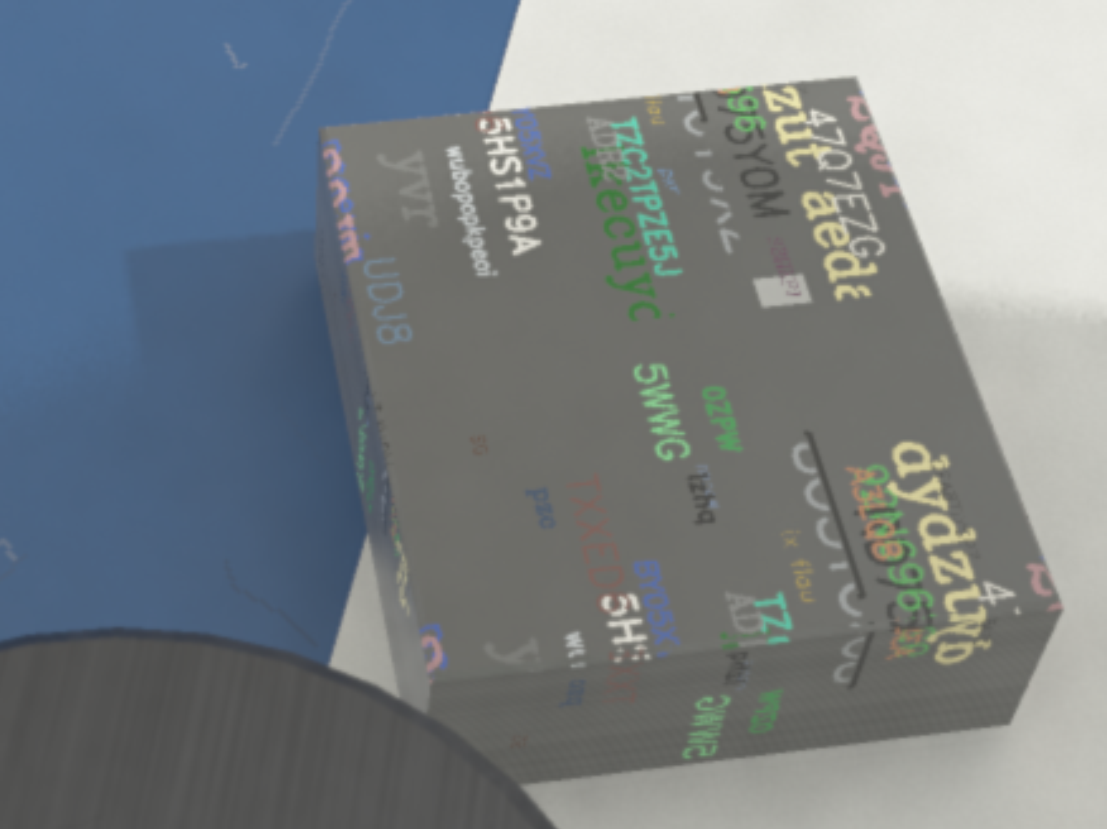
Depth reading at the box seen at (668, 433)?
29.7 cm
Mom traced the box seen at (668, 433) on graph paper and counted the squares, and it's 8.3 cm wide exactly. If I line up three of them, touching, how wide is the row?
24.9 cm
